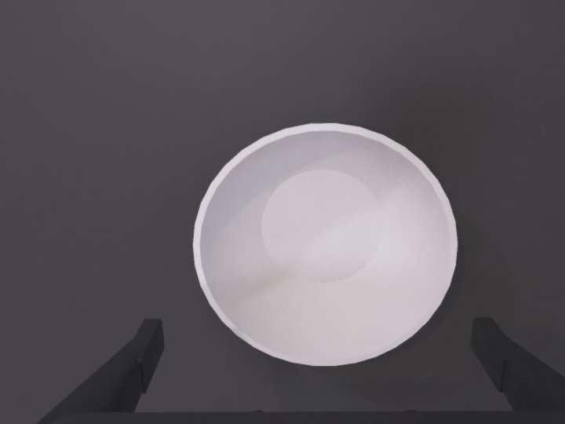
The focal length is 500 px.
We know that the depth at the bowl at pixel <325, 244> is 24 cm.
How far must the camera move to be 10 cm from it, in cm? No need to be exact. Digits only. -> 14
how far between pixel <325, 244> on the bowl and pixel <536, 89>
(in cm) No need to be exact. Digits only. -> 12
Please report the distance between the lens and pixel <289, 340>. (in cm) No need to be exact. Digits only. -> 23
